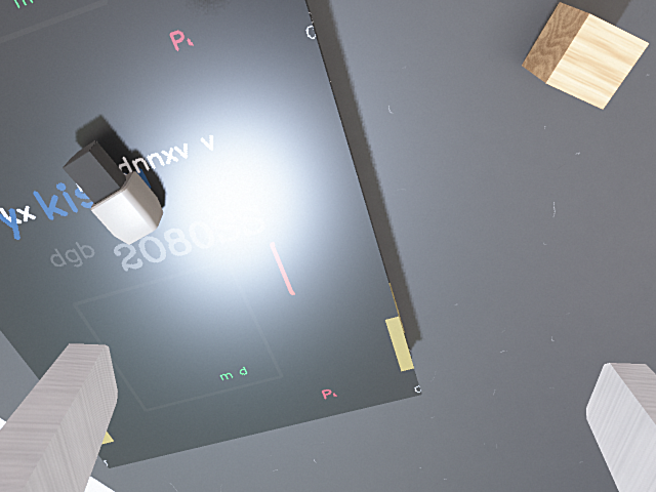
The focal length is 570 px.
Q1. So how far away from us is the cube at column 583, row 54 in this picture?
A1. Along the camera's viewing axis, the cube at column 583, row 54 is 19.8 cm out.

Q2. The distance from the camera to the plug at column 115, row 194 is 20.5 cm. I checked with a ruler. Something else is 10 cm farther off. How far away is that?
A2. That would be 30.5 cm.

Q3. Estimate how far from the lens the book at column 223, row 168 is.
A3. The distance between the lens and the book at column 223, row 168 is 22.1 cm.

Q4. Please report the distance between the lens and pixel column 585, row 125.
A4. The camera is separated from pixel column 585, row 125 by 25.1 cm.

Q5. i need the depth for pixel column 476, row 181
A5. The depth of pixel column 476, row 181 is 26.2 cm.

